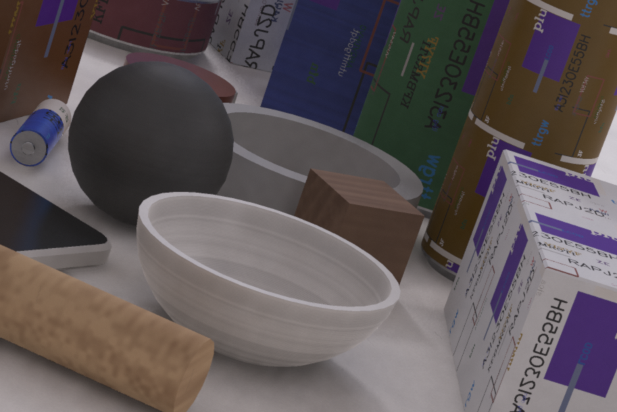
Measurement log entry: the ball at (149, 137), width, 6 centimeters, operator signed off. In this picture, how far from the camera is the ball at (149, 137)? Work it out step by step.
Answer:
Real size ≈ 6.0 cm, as given
Opposite edges: (71, 167), (224, 109)
Apparent size = √((224 - 71)² + (167 - 109)²) = 164 px
Focal length ≈ 2150 px
Distance from the camera = focal length · real size / apparent size = 2150 · 6.0 / 164 = 78.7 cm
